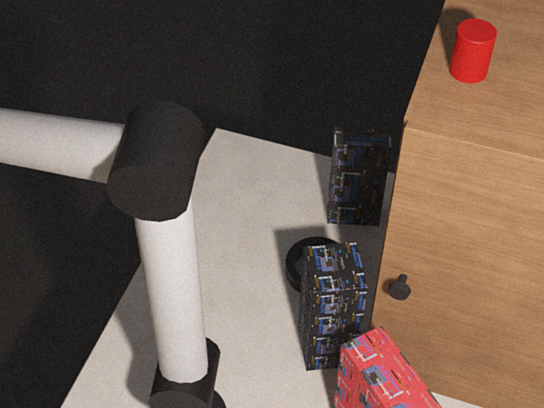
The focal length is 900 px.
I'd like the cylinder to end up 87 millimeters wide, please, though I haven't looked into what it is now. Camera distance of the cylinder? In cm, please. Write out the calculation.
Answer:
True span ≈ 4.0 cm
Opposite edges: (454, 46), (491, 55)
Span in pixels = √((491 − 454)² + (55 − 46)²) = 38 px
Distance = focal length × true span / span in pixels = 900 × 4.0 / 38 = 94.7 cm
